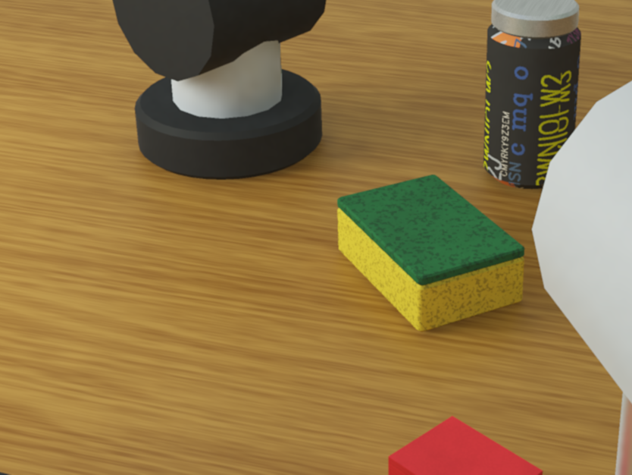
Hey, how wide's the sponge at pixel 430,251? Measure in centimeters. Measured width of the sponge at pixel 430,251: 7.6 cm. 7.6 cm
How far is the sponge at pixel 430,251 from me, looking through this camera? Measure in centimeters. about 70.7 cm
